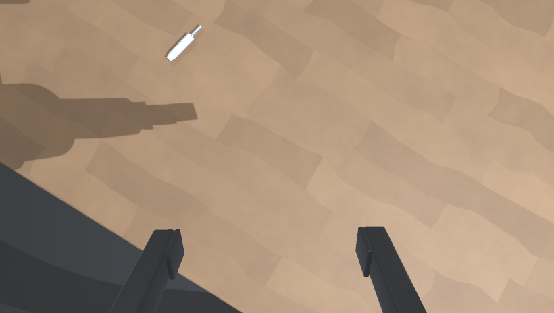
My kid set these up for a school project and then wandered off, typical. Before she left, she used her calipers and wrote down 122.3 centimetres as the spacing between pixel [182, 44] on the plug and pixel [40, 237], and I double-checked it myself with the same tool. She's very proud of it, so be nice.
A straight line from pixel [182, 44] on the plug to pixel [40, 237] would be 122.3 centimetres long.
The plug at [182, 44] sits 42.6 centimetres from the camera.
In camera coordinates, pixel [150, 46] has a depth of 43.6 centimetres.
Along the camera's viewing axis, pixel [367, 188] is 42.1 centimetres out.
